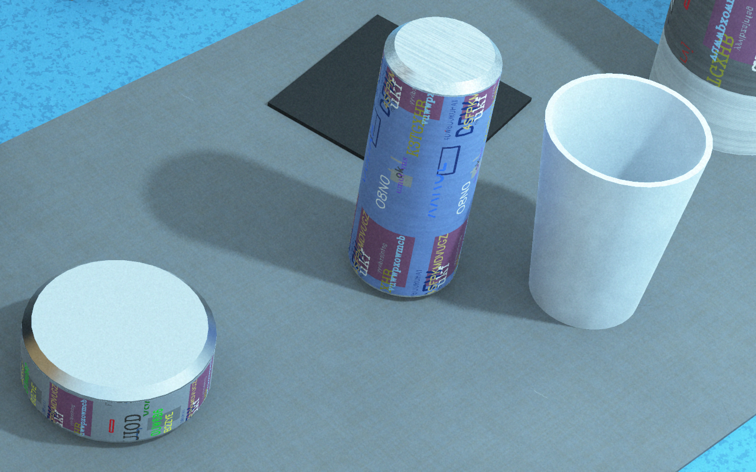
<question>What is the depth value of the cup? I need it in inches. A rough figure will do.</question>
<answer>~40 in</answer>
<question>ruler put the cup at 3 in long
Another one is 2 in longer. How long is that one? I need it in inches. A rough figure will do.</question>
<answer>5 in</answer>
